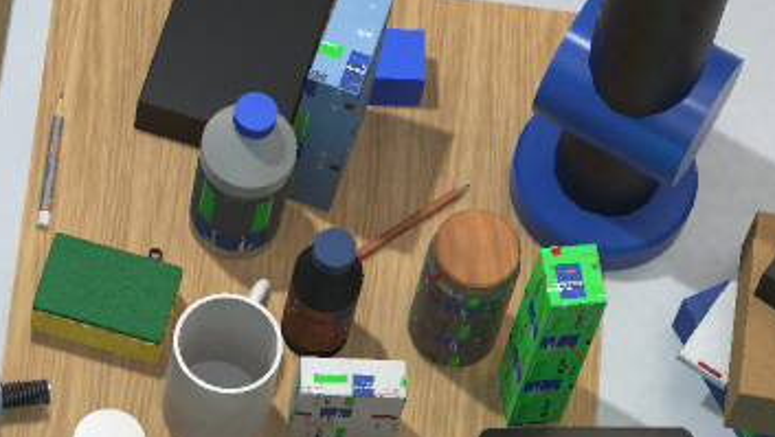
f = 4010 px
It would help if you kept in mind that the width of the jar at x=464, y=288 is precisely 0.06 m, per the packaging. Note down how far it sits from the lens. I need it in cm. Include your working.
Actual size ≈ 6.0 cm (from the question)
Edge pixels: (421, 274), (509, 303)
Size in the image = sqrt((509 - 421)^2 + (303 - 274)^2) = 93 px
Depth = focal length * actual size / size in the image = 4010 * 6.0 / 93 = 258.7 cm
